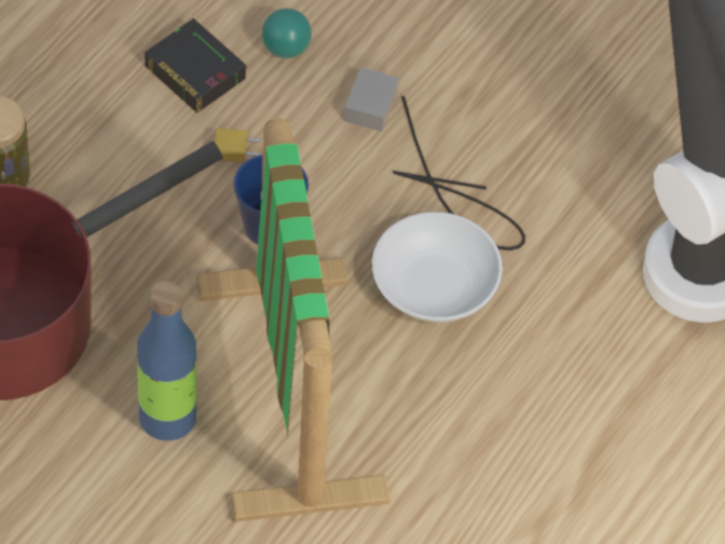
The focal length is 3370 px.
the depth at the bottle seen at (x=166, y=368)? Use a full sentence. The bottle seen at (x=166, y=368) is at a depth of 3.38 metres.
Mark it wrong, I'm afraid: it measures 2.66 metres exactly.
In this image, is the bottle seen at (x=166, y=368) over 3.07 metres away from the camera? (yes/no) No
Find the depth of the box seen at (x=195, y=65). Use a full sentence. The camera is separated from the box seen at (x=195, y=65) by 2.94 metres.
